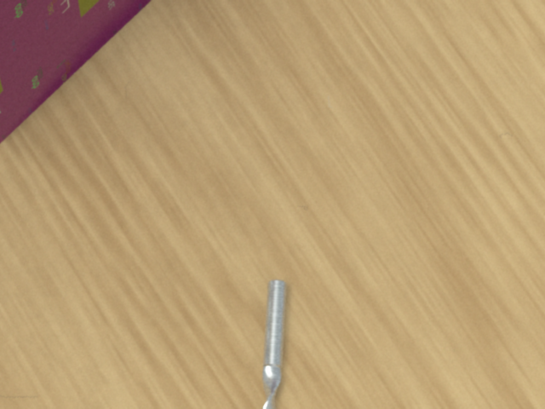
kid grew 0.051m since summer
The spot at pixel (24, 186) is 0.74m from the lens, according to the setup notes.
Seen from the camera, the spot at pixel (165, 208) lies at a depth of 0.74m.
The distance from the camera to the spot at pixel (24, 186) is 0.74m.
